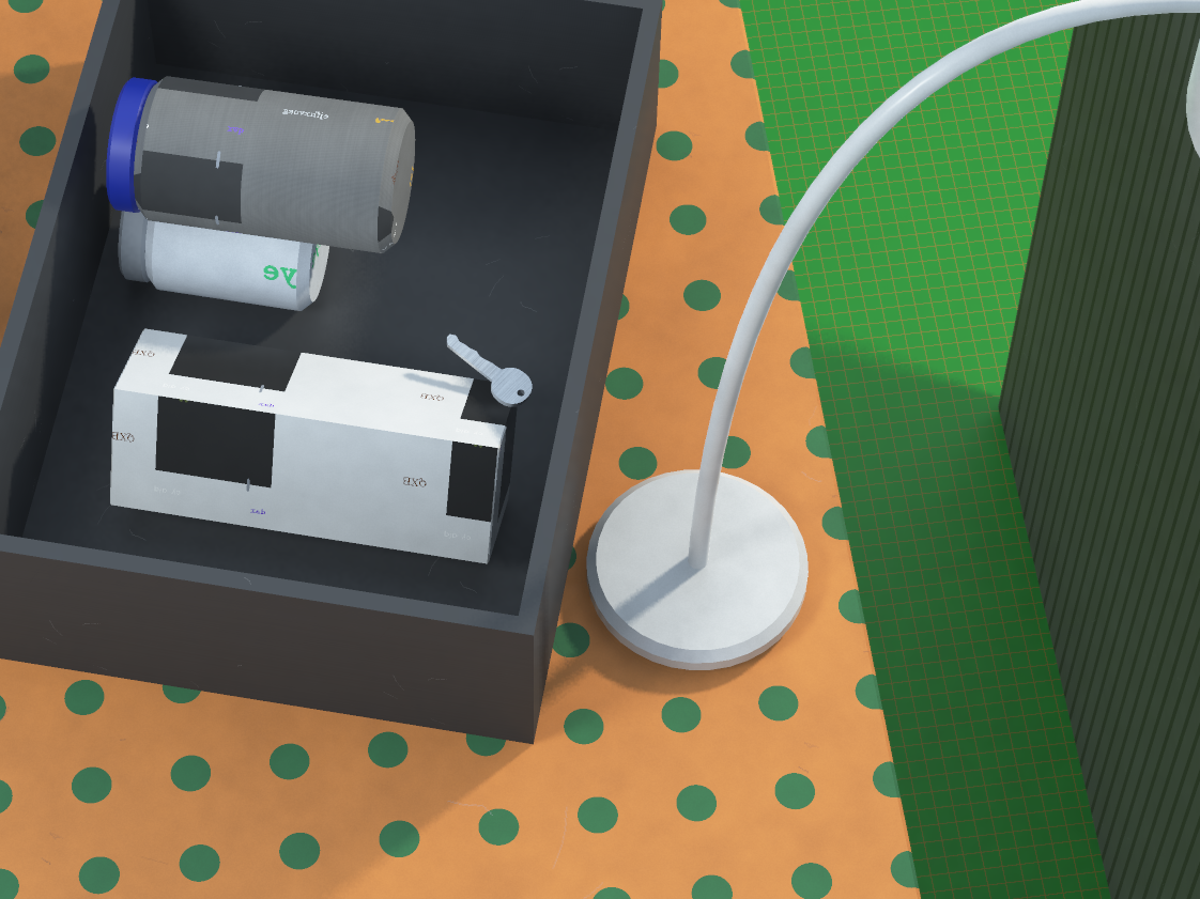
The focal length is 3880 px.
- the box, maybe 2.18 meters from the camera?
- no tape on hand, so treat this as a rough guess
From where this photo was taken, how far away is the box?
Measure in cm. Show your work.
Physical span: about 9.6 cm
Opposite edges: (297, 533), (324, 356)
Span in pixels = sqrt((324 - 297)^2 + (533 - 356)^2) = 179 px
Distance = focal length * physical span / span in pixels = 3880 * 9.6 / 179 = 208.1 cm
